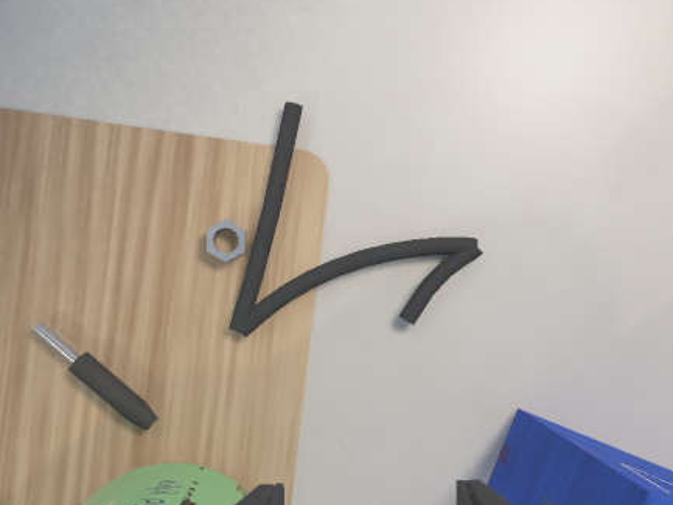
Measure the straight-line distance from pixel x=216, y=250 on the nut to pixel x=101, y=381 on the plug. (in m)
0.057 metres.
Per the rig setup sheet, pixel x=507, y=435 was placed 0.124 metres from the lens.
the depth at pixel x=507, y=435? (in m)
0.124 metres.
